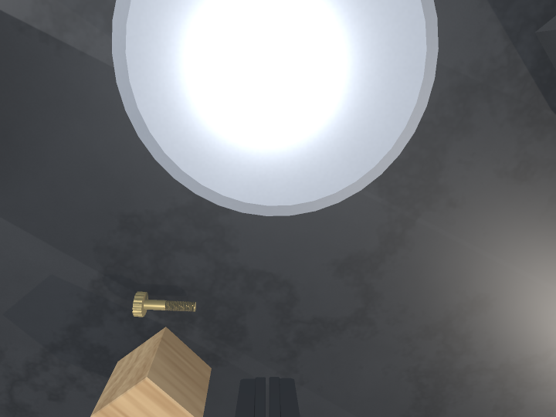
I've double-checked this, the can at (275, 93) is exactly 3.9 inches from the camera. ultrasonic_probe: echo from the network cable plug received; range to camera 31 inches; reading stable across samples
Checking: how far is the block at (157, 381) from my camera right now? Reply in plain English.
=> 10.5 inches.
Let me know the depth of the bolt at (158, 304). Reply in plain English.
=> 11.4 inches.
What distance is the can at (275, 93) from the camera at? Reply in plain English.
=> You said it's 3.9 inches.
